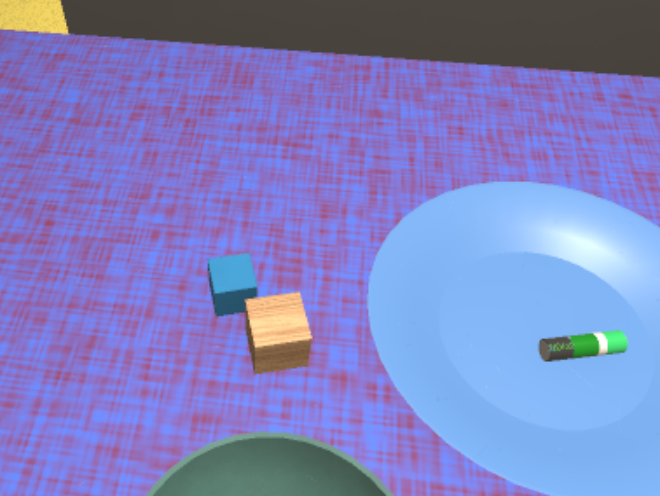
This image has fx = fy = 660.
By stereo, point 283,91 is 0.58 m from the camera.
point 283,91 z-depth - 0.58 m.
